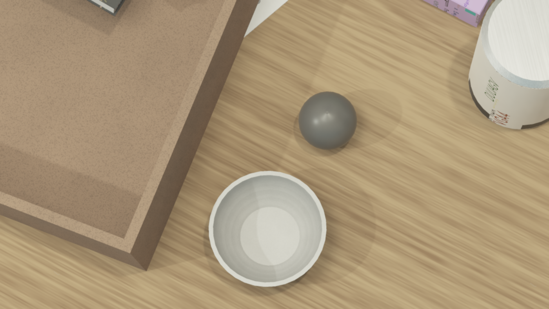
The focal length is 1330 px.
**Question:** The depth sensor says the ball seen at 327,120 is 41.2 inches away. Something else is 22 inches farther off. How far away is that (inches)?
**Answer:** 63.2 inches

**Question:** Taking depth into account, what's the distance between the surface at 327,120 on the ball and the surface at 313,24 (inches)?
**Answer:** about 4.3 inches

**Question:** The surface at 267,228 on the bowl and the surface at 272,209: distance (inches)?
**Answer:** about 0.6 inches

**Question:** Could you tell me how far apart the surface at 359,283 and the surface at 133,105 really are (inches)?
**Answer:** about 9.3 inches

